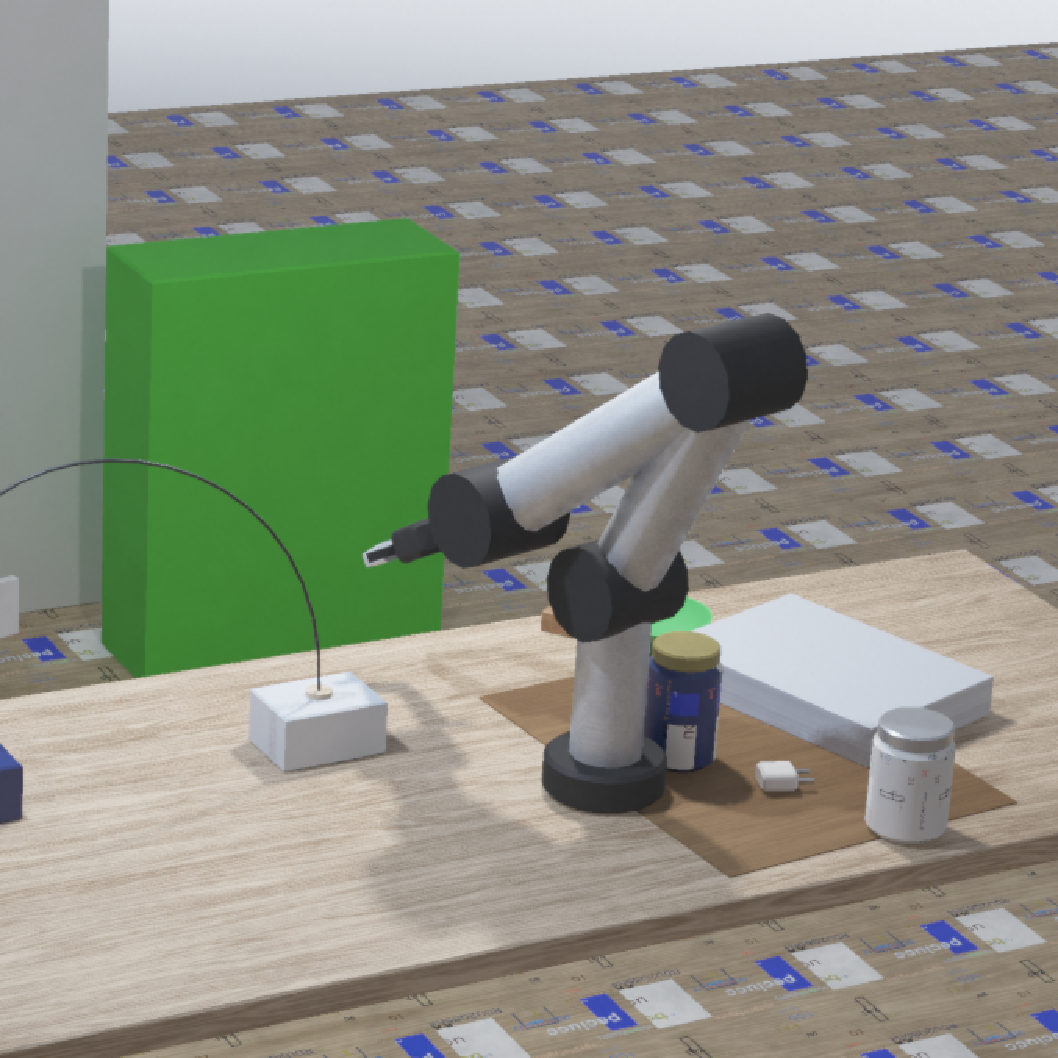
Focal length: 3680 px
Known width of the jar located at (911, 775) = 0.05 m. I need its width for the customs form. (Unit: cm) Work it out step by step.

True size ≈ 5.0 cm, as given
So the width is 5.0 cm.
